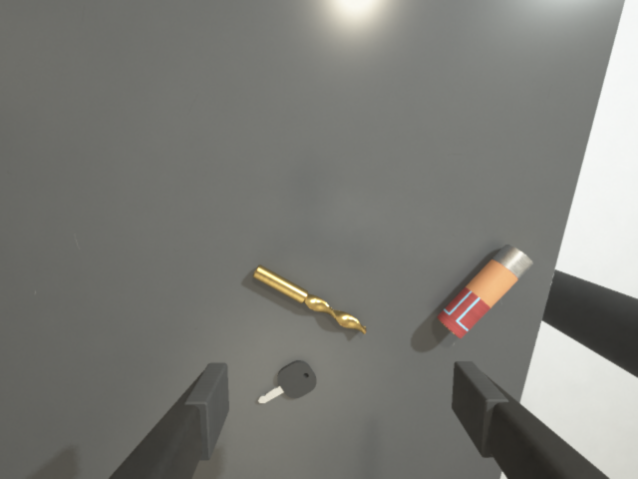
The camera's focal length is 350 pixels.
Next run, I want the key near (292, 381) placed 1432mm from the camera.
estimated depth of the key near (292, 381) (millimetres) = 255
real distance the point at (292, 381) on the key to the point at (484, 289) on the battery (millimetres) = 150
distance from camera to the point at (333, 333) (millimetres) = 253
